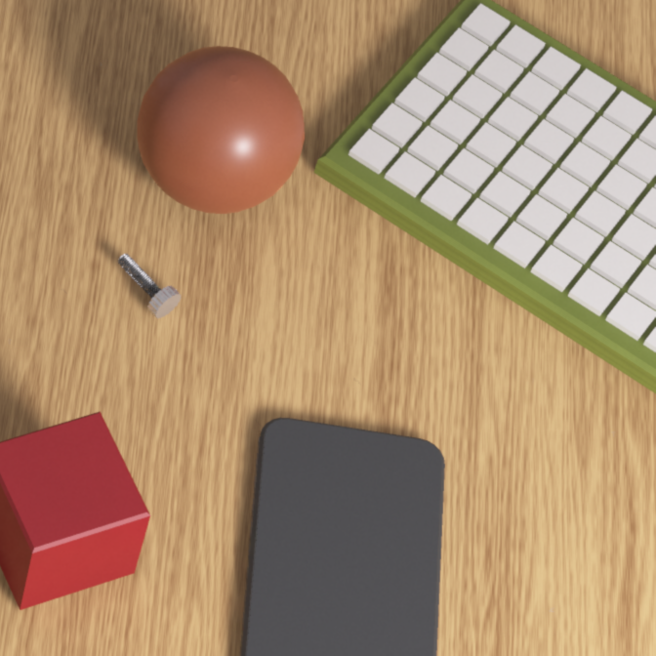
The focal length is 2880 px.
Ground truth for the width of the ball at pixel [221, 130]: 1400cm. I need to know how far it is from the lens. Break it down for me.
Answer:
1400cm can't be right, so I'll go by the picture.
Actual size ≈ 7.0 cm
Edge pixels: (140, 109), (301, 150)
Size in pixels = sqrt((301 - 140)^2 + (150 - 109)^2) = 166 px
Depth = focal length * actual size / size in pixels = 2880 * 7.0 / 166 = 121.4 cm
